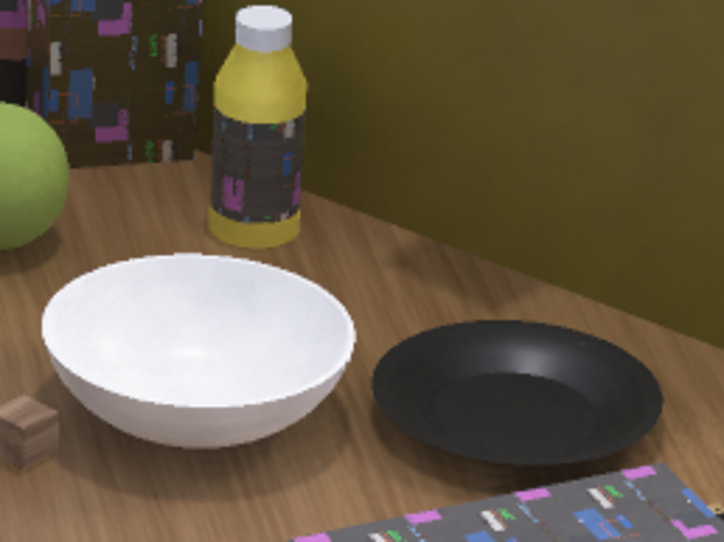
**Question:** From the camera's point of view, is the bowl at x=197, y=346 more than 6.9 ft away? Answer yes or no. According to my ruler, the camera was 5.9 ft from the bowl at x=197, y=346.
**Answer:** no

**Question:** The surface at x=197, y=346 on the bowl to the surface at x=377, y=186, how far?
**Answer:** about 0.5 ft

